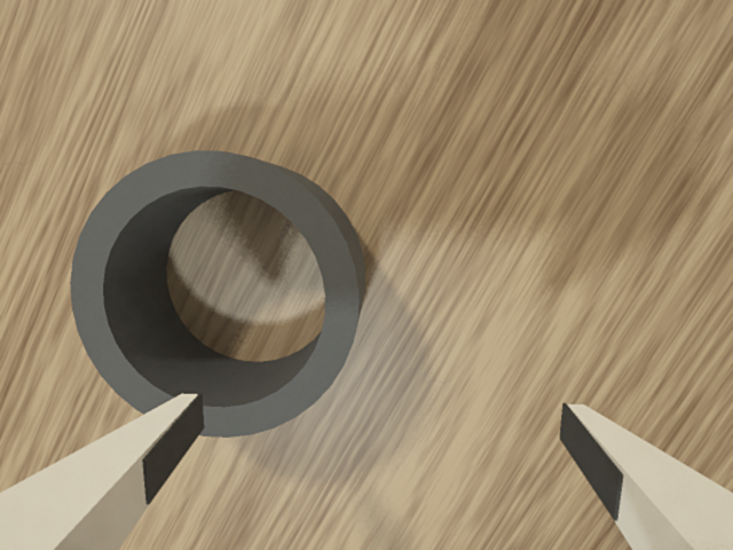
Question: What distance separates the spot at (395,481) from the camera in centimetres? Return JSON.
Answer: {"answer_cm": 22.3}

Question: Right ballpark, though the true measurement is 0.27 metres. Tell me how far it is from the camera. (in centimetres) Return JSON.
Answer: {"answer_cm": 27}

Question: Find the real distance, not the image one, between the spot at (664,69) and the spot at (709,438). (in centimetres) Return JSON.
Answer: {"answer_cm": 19.2}

